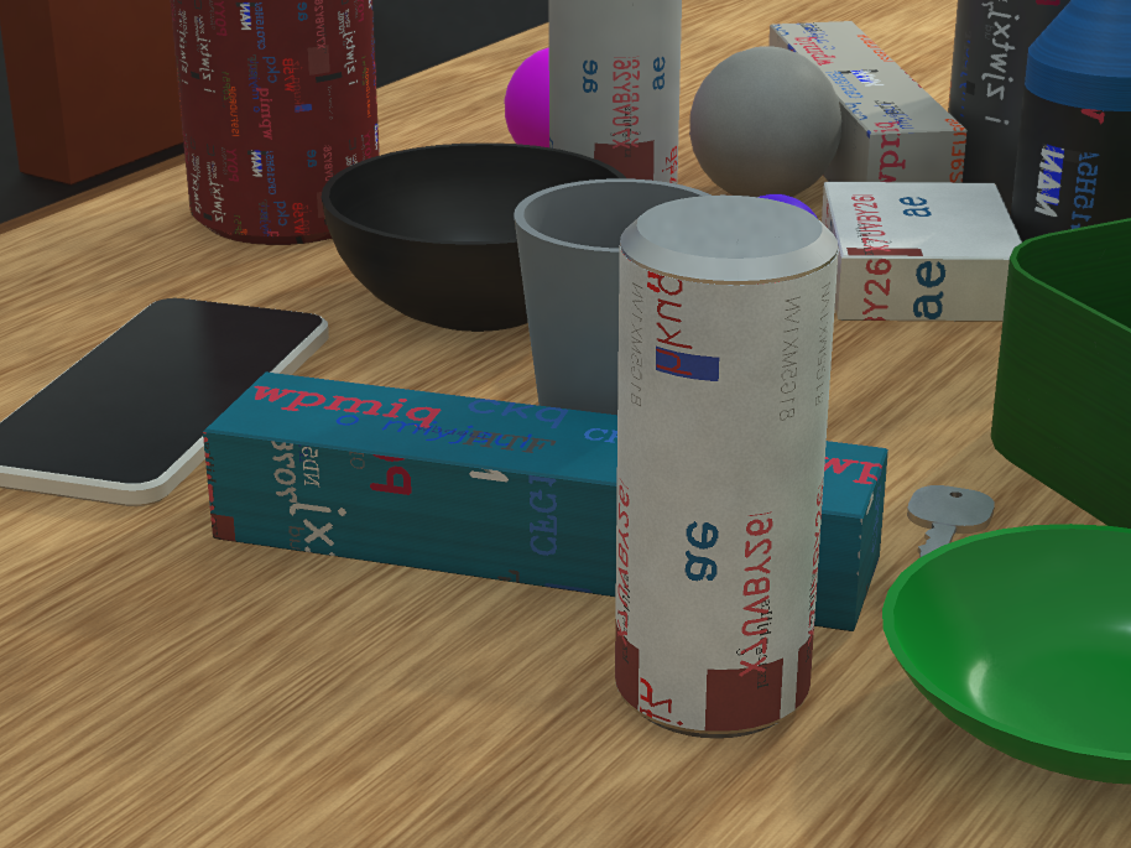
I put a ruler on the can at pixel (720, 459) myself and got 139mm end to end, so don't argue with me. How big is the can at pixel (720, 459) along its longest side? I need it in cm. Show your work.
Physical size: about 13.9 cm (from the question)
There's nothing to calculate: the length is 13.9 cm.
